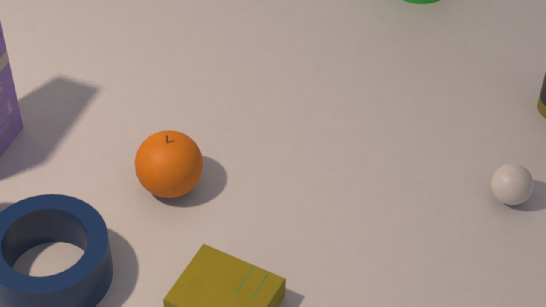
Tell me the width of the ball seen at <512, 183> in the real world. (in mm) Maybe 39 millimetres.
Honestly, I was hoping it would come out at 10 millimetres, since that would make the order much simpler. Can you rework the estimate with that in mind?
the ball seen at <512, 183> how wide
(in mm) Something like 39 millimetres.
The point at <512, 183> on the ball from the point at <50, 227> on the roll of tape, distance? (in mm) Close to 433 millimetres.
